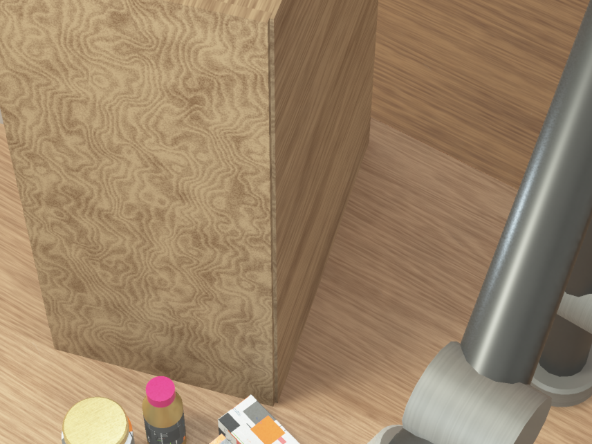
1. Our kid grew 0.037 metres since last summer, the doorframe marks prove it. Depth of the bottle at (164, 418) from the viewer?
approx. 1.596 metres
